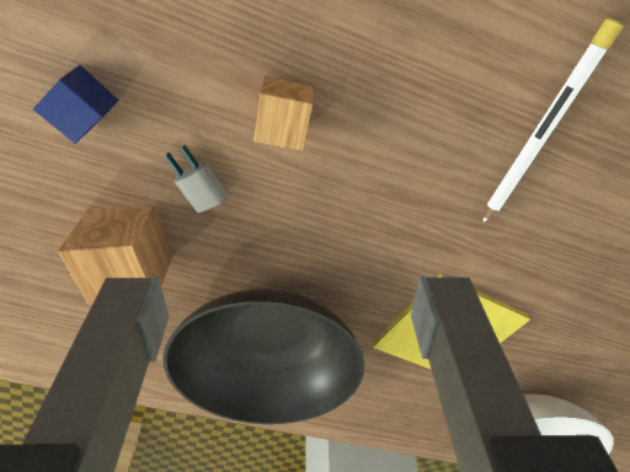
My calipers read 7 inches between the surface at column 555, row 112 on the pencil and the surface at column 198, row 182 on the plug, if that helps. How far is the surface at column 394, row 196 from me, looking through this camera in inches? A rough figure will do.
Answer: About 10 inches.
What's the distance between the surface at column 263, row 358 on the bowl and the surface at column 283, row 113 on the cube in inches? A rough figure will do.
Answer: About 8 inches.
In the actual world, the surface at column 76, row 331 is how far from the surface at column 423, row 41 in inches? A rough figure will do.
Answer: About 11 inches.
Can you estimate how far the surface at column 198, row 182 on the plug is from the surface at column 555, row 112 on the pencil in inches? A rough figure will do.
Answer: 7 inches.
